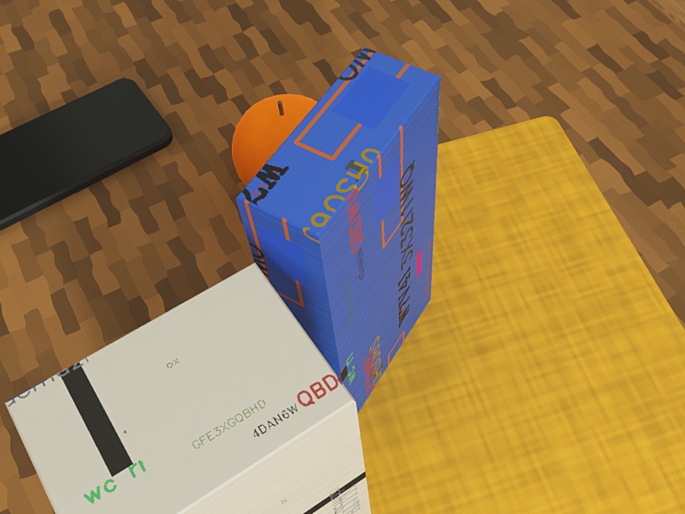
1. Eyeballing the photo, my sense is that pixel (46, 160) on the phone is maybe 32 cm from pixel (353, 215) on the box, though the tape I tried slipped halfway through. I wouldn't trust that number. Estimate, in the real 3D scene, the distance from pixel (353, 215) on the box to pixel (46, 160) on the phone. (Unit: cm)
31.3 centimetres.
